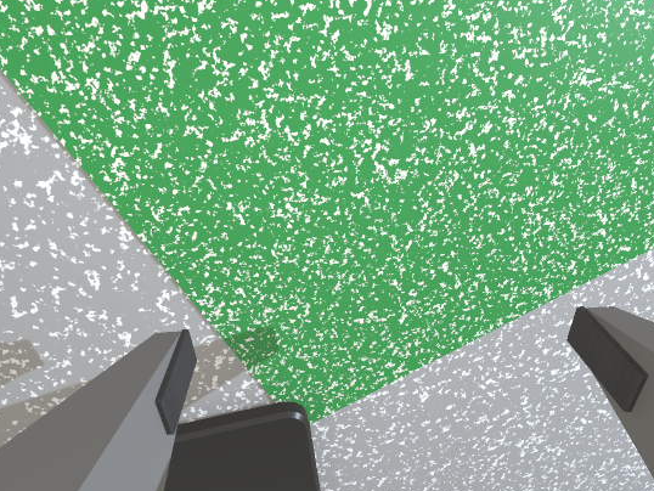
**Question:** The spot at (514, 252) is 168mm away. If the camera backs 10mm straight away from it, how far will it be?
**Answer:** 178mm

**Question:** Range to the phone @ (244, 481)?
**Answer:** 179mm

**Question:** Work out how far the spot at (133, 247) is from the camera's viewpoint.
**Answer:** 134mm

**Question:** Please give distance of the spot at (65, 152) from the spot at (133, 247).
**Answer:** 34mm

